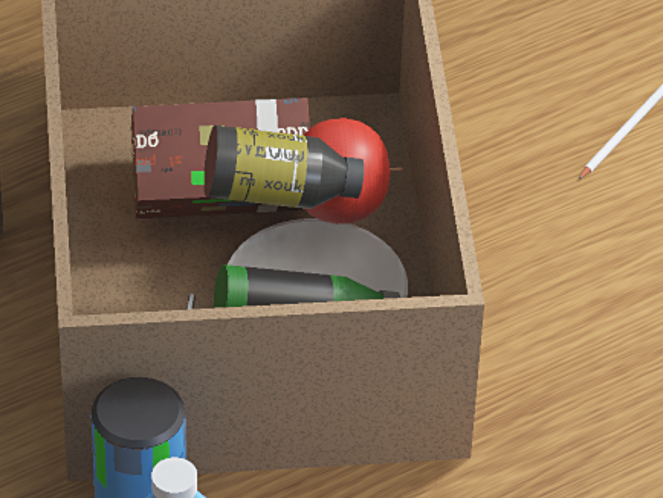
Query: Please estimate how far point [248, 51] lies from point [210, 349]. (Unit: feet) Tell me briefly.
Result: Between point [248, 51] and point [210, 349], the distance is 1.3 feet.
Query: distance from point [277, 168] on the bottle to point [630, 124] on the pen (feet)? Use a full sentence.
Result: Measured in 3D, the distance from point [277, 168] on the bottle to point [630, 124] on the pen is 1.3 feet.
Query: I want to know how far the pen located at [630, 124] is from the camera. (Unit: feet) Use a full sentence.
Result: The range from the camera to the pen located at [630, 124] is 8.7 feet.
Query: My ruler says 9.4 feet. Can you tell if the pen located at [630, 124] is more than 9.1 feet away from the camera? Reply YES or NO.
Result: YES.
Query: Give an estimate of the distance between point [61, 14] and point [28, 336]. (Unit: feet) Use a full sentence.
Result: In the real scene, point [61, 14] and point [28, 336] are separated by 1 foot, point to point.
